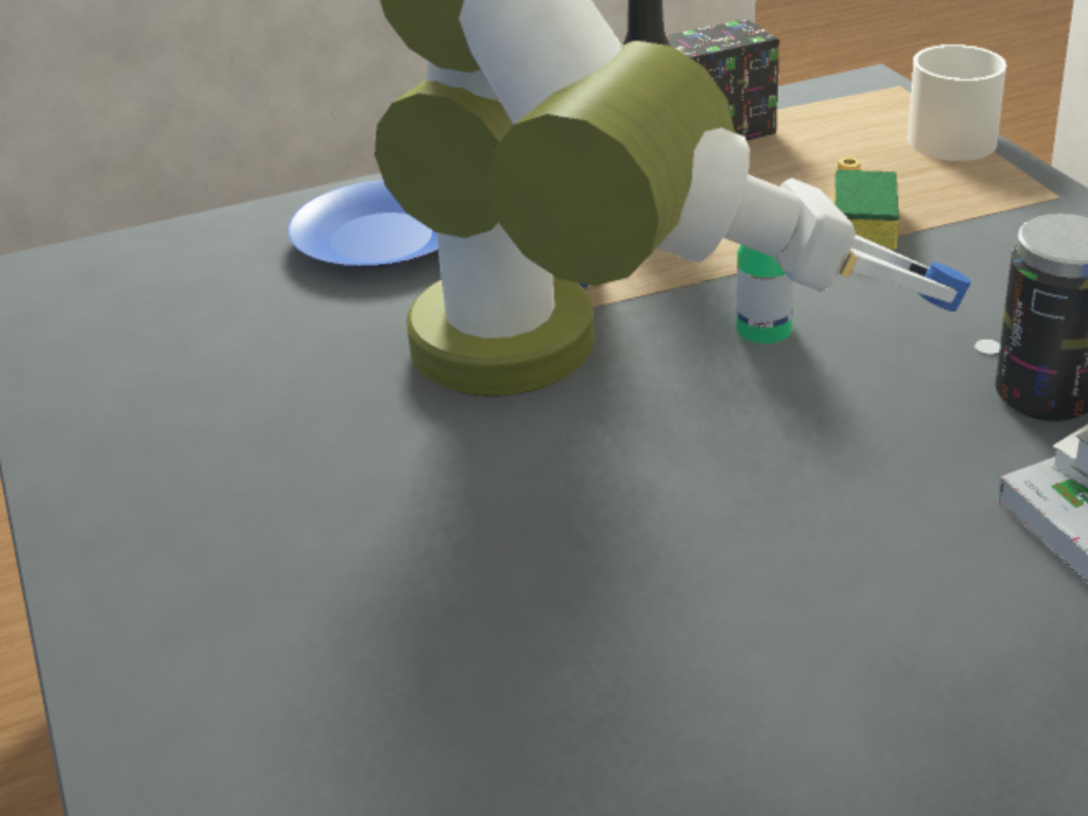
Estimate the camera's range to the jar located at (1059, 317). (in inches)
39.7 in

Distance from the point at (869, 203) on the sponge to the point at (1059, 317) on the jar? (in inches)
11.8 in

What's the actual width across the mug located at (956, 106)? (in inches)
3.4 in

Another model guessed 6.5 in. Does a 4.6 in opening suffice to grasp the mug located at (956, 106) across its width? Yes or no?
yes

